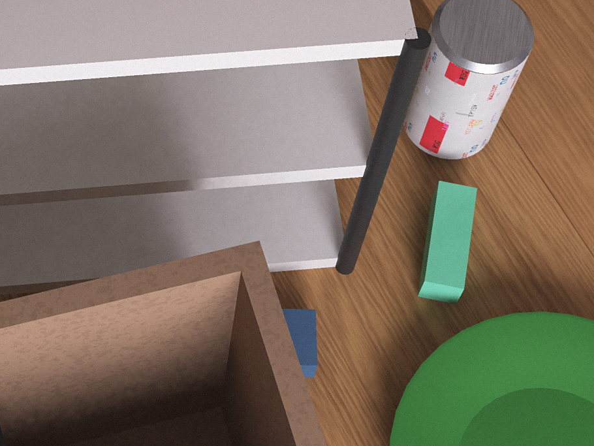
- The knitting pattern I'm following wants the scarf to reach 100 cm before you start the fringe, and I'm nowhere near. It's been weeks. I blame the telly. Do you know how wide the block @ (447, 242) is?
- 3 cm
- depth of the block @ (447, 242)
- 88.6 cm
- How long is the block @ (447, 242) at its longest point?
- 8.2 cm
